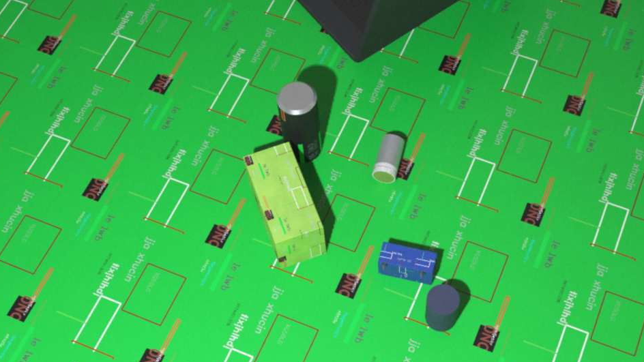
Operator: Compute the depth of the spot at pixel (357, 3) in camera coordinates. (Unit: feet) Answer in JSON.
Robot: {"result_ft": 5.1}
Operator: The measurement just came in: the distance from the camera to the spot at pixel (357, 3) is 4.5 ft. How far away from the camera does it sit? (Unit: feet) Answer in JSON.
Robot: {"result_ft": 4.5}
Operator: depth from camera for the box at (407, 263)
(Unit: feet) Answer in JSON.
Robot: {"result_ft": 3.8}
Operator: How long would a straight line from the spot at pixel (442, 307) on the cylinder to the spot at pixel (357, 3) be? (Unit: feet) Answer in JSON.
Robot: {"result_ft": 1.5}
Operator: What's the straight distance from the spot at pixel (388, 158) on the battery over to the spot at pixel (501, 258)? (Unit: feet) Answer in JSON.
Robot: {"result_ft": 0.6}
